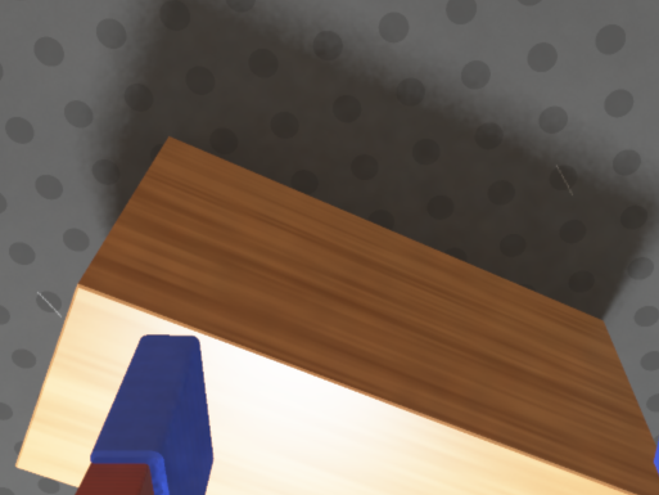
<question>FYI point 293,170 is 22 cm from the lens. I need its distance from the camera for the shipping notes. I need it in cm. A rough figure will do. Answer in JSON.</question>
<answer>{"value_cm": 22}</answer>
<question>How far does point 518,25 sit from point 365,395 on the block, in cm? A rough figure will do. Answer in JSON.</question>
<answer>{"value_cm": 10}</answer>
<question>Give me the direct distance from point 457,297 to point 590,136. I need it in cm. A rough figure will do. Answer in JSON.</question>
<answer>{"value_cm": 5}</answer>
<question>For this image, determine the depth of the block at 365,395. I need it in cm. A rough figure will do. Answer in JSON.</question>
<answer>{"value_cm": 16}</answer>
